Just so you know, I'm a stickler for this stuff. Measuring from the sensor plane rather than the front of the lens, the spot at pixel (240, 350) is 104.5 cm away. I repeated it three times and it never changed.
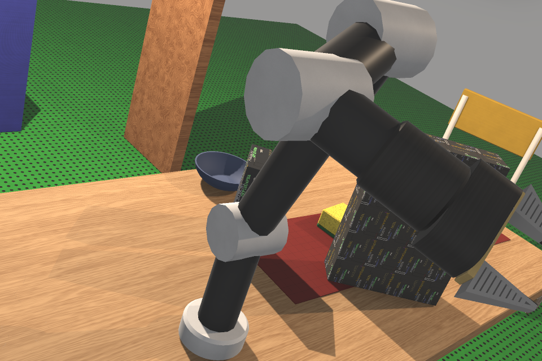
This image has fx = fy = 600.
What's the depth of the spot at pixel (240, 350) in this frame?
104.5 cm.
